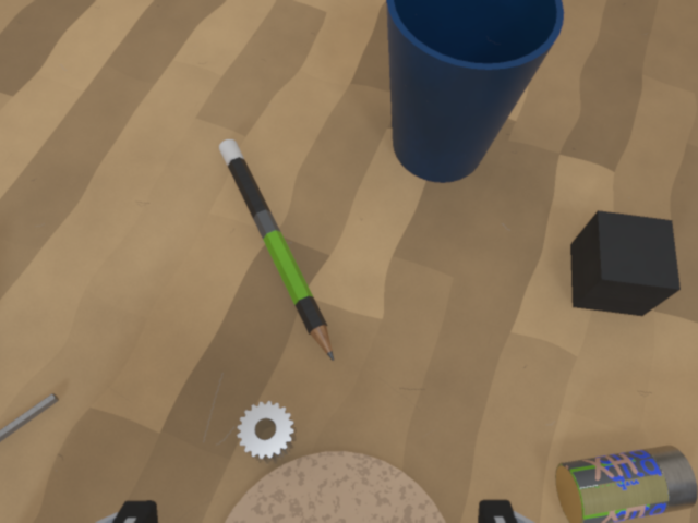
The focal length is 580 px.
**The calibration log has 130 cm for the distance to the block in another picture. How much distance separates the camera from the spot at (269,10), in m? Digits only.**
0.369

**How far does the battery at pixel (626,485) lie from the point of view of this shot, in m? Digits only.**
0.228

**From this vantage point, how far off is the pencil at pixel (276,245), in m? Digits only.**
0.289

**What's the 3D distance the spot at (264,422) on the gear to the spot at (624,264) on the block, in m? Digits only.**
0.174

